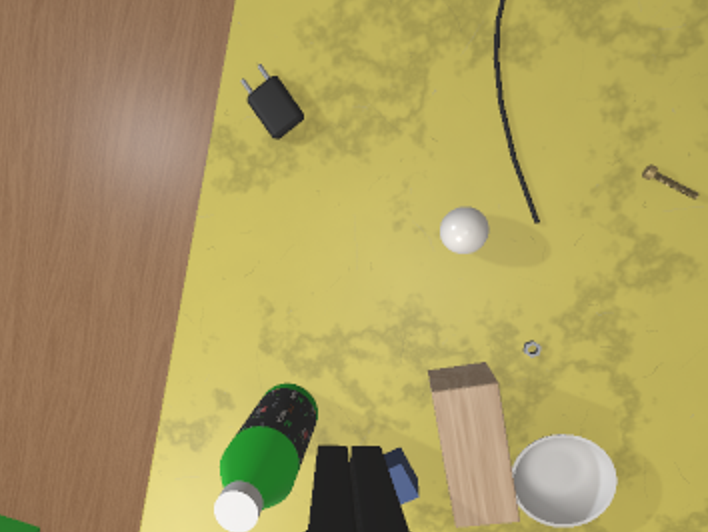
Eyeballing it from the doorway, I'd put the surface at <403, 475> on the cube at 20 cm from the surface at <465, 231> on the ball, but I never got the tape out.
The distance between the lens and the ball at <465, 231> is 43.9 cm.
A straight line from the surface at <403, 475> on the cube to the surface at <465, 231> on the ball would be 22.2 cm long.
